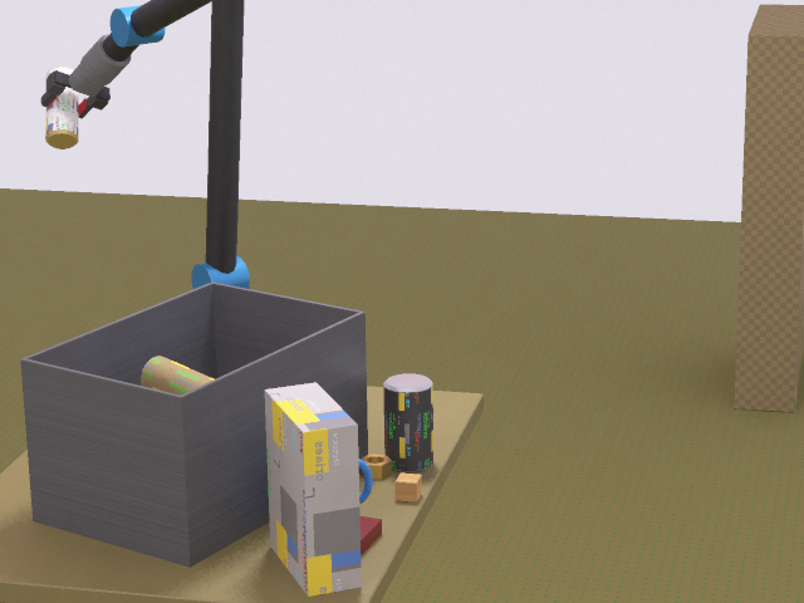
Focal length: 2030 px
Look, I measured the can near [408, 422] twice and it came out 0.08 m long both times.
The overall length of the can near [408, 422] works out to 0.08 m.
